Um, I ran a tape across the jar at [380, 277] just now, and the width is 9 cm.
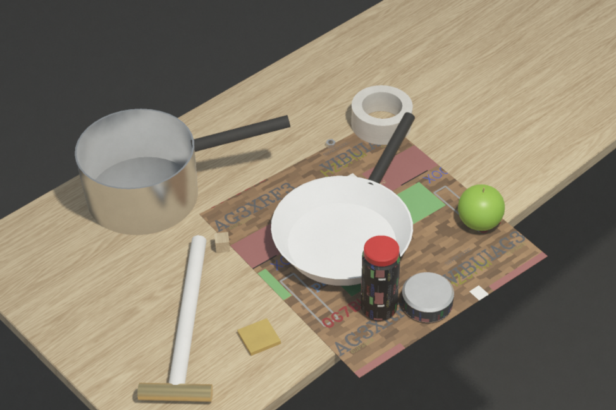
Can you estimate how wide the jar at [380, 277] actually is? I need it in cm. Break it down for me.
Actual size = 9.0 cm (as stated)
Answer: 9.0 cm
